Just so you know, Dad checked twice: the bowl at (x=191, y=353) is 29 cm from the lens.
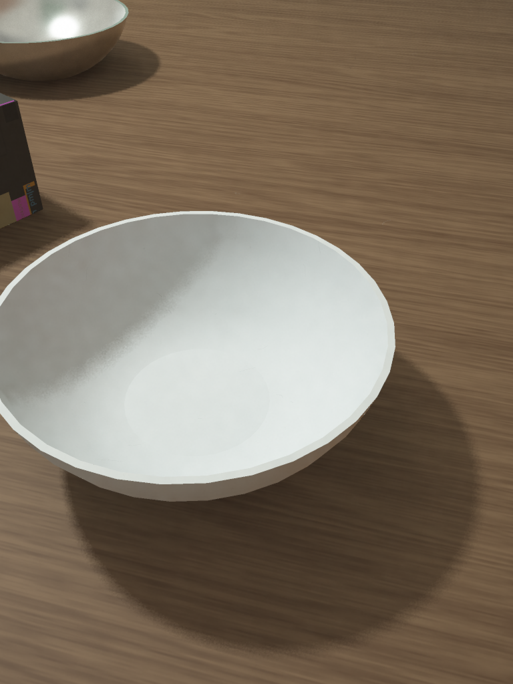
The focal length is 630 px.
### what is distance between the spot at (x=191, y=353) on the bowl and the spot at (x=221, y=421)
around 4.3 cm

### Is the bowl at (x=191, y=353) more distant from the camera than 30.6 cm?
no

